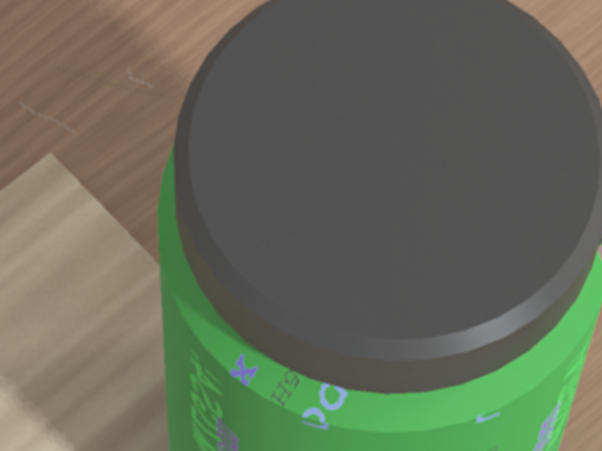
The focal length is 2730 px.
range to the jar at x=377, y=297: 34 centimeters
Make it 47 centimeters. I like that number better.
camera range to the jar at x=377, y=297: 34 centimeters
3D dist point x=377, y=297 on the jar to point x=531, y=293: 2 centimeters
